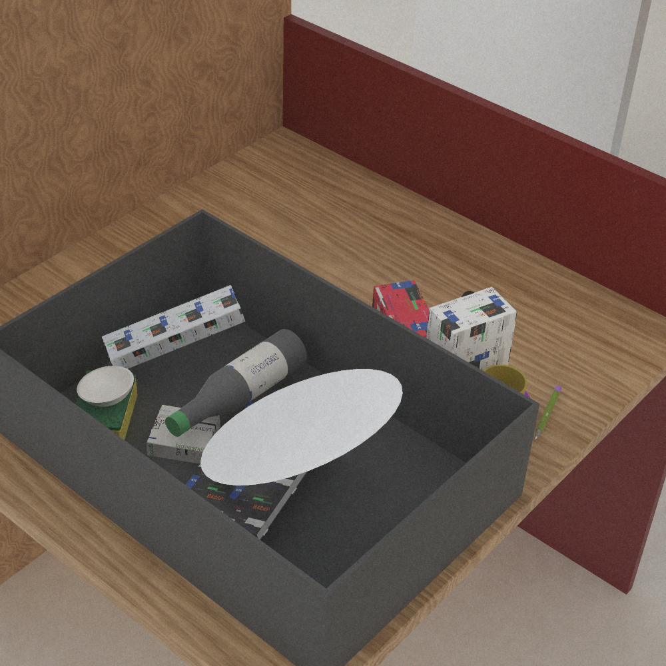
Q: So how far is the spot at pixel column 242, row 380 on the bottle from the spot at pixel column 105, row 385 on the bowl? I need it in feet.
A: 0.6 feet.
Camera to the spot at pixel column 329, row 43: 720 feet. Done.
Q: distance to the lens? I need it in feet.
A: It looks closer to 7.1 feet, so I'd double-check that 720 feet.
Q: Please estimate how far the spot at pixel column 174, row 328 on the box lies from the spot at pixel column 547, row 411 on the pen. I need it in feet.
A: 1.8 feet.
